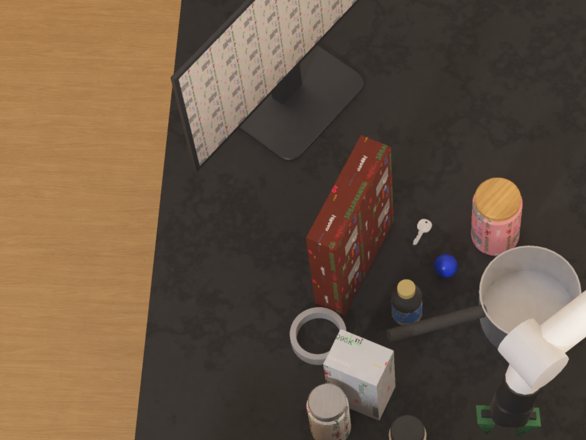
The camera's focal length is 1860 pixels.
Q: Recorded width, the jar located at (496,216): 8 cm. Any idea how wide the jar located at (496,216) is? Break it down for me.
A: Physical size = 8.0 cm (from the question)
Answer: 8.0 cm
